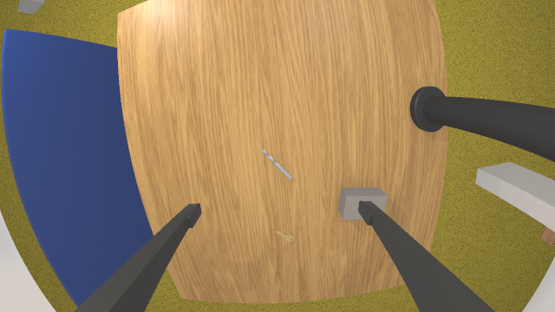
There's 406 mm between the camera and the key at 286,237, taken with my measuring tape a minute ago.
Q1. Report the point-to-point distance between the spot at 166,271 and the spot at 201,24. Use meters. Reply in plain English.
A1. The spot at 166,271 and the spot at 201,24 are 1.493 metres apart.

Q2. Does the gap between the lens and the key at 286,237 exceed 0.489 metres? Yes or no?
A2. No.

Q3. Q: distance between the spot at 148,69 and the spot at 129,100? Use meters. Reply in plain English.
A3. The vector from the spot at 148,69 to the spot at 129,100 has a length of 0.071 metres.

